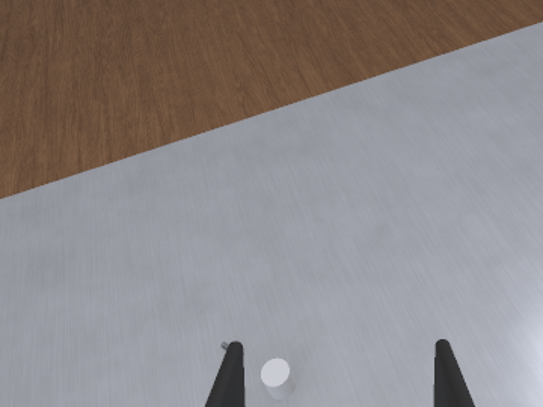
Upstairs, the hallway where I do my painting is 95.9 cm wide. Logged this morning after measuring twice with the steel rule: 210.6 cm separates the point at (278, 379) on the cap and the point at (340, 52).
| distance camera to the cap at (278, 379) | 50.3 cm |
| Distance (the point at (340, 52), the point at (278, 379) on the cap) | 210.6 cm |
